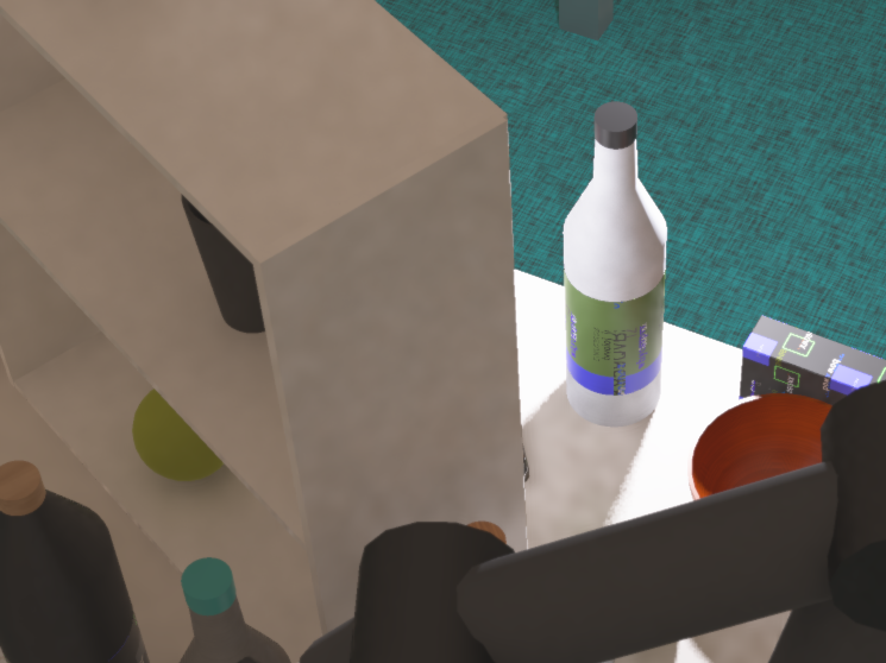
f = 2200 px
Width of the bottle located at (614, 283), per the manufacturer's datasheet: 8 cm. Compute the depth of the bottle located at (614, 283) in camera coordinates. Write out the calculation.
True span = 8.0 cm (as stated)
Edges: (564, 264), (665, 264)
Apparent span = 665 - 564 = 101 px
Distance from the camera = focal length · true span / apparent span = 2200 · 8.0 / 101 = 174.3 cm
